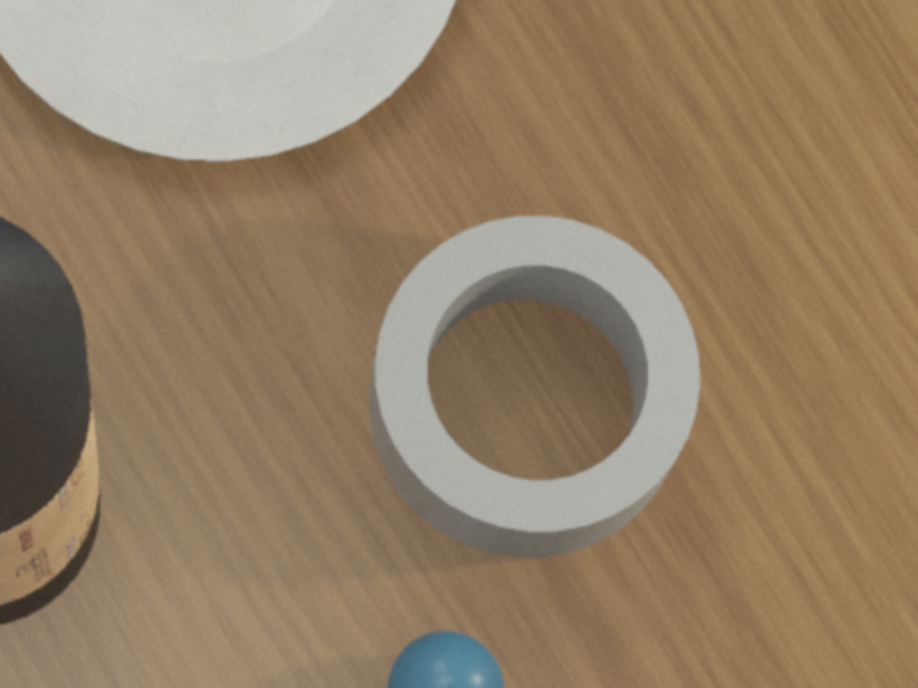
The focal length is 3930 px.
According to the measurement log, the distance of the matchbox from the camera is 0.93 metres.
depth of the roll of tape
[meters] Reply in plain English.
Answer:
I'd estimate 1.37 metres.
